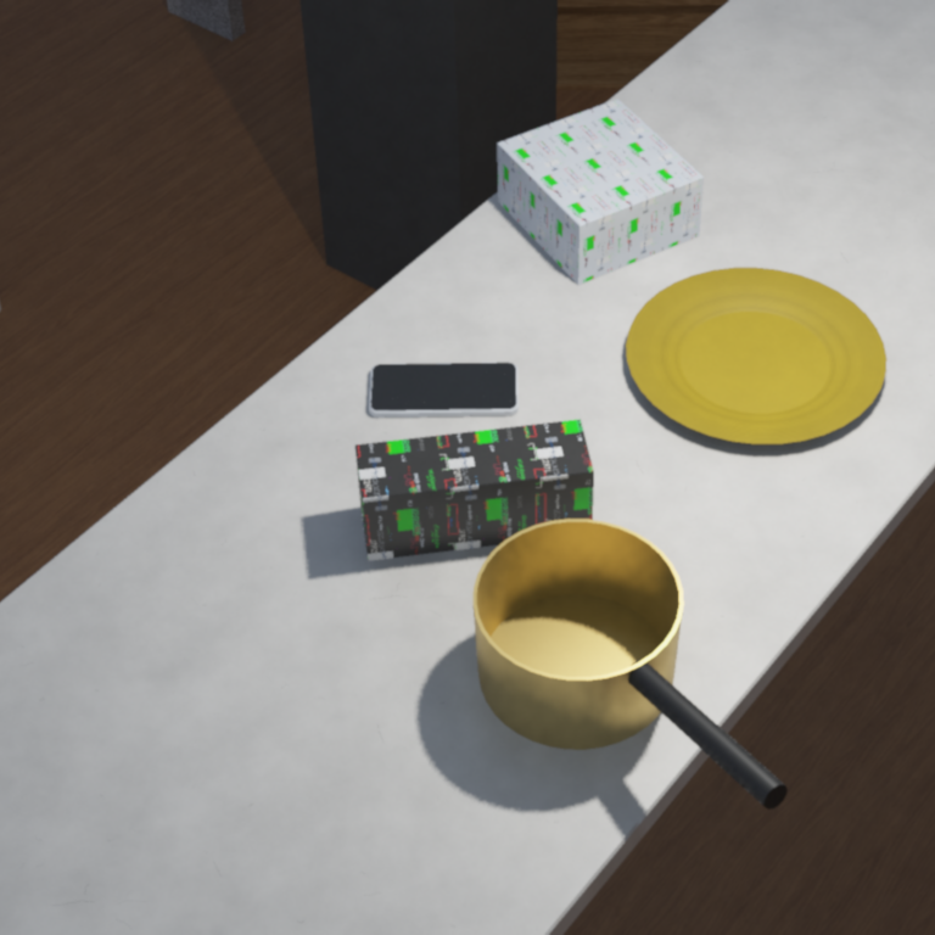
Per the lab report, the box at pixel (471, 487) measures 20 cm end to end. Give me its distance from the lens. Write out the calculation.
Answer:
Real span ≈ 20.0 cm (from the question)
Edge pixels: (361, 502), (593, 475)
Span in the image = √((593 - 361)² + (502 - 475)²) = 234 px
Focal length ≈ 1950 px
Distance = focal length × real span / span in the image = 1950 × 20.0 / 234 = 166.7 cm
